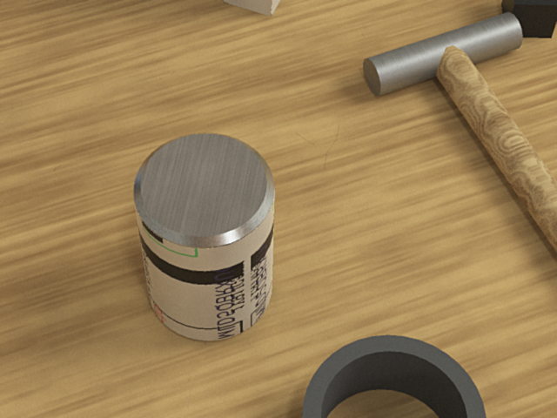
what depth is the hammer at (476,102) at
Close to 0.727 m.
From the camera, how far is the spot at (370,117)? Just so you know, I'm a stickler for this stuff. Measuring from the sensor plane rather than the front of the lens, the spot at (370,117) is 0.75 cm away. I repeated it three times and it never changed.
About 0.748 m, going by the photo. Is 0.75 cm a typo?
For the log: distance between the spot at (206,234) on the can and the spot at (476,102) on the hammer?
About 0.248 m.
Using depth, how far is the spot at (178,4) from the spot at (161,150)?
Straight line: 0.243 m.
